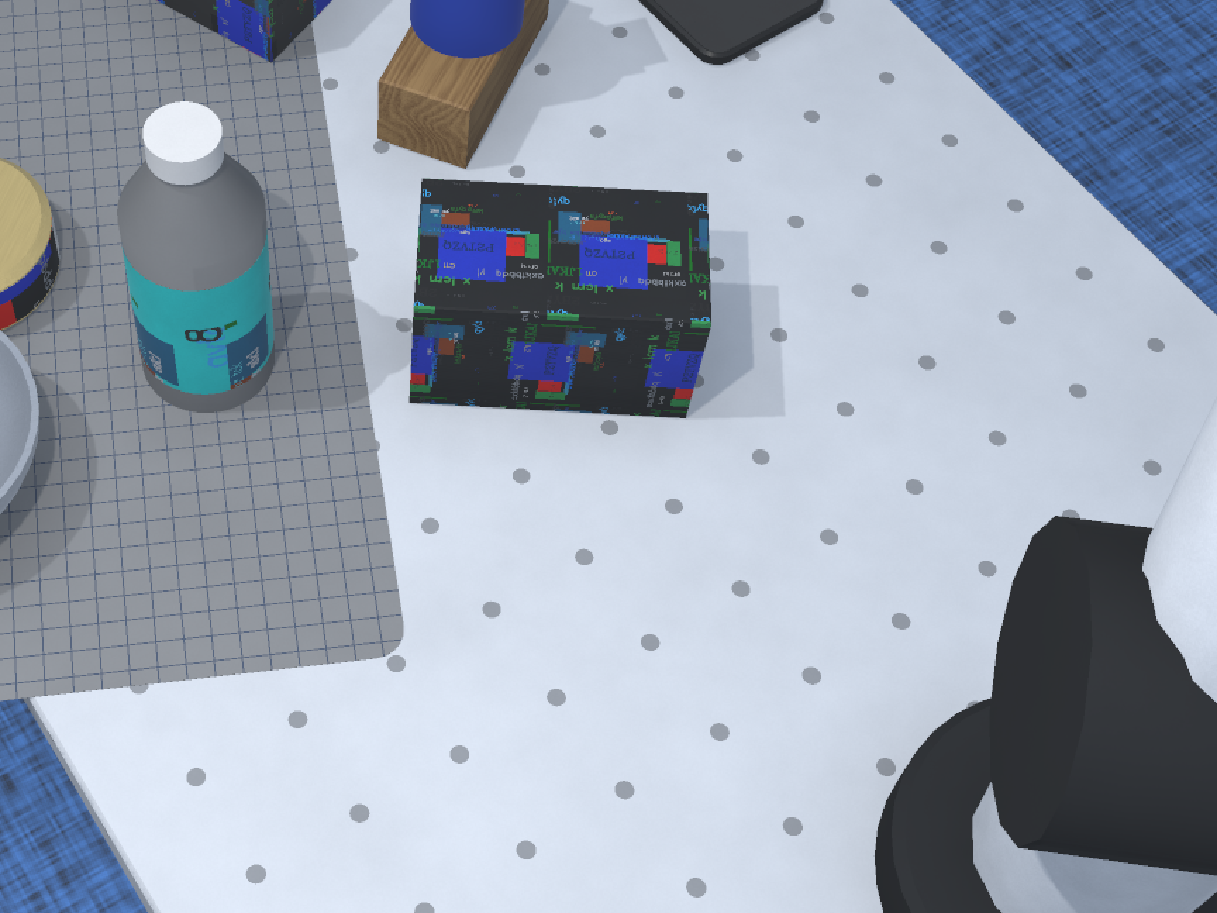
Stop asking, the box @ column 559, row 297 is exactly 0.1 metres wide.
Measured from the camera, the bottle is 0.619 metres away.
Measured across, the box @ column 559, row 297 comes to 0.1 metres.
